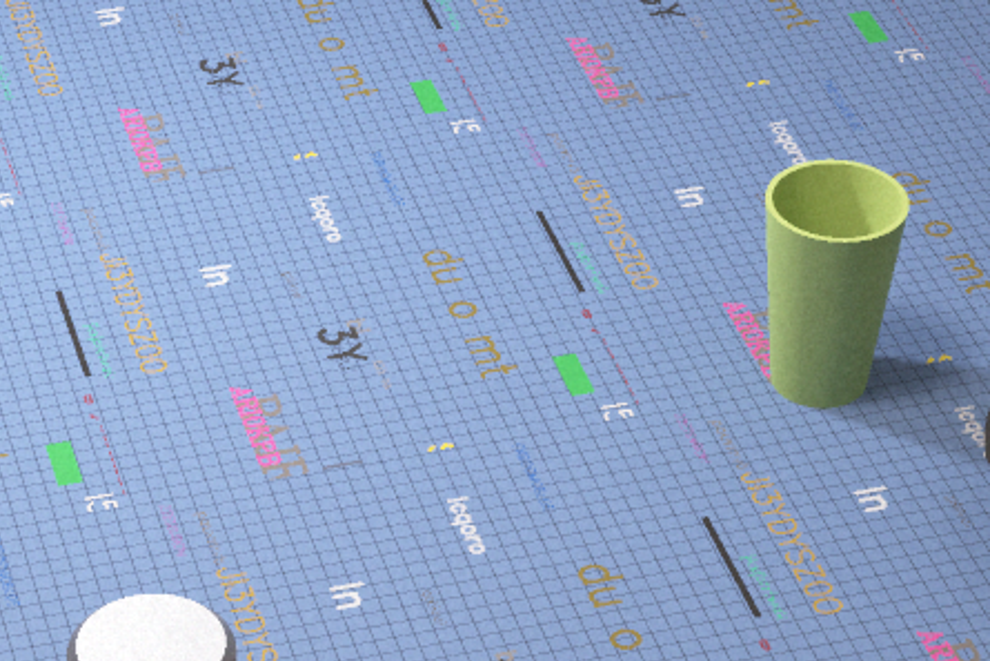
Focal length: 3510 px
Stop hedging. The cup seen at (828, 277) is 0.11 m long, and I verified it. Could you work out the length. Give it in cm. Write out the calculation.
Real size = 11.0 cm (from the question)
No estimate is needed, so the answer is 11.0 cm.
